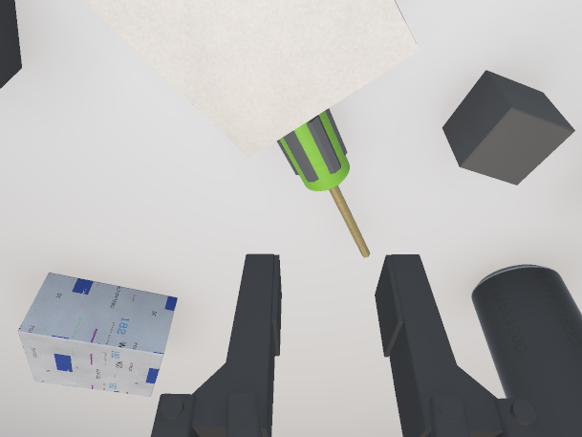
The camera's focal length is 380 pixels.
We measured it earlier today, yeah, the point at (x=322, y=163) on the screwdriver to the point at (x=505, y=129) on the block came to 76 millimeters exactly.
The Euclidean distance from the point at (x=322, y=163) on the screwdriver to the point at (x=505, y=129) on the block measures 76 millimeters.
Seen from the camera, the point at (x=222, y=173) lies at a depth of 218 millimeters.
